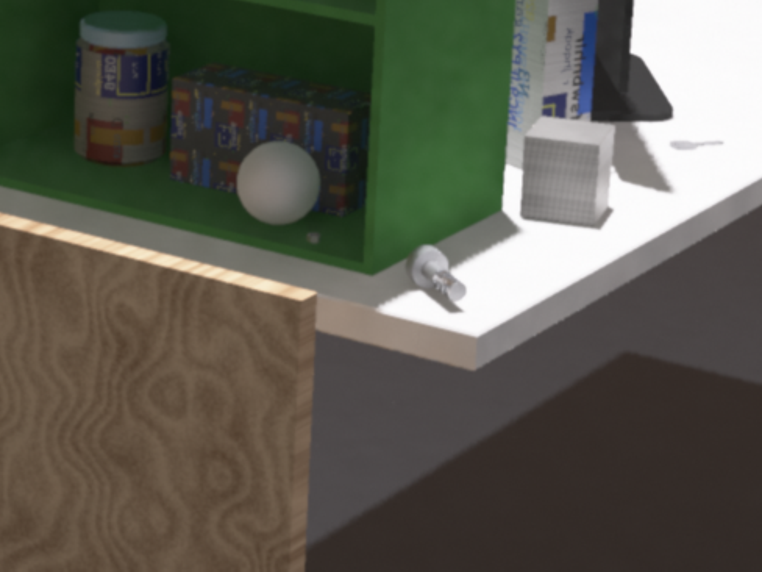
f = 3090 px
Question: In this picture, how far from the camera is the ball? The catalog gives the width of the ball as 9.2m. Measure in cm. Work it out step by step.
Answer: 9.2m can't be right, so I'll go by the picture.
Physical size ≈ 6.5 cm
Edges: (249, 154), (307, 212)
Size in pixels = √((307 - 249)² + (212 - 154)²) = 82 px
Distance = focal length · physical size / size in pixels = 3090 · 6.5 / 82 = 244.9 cm
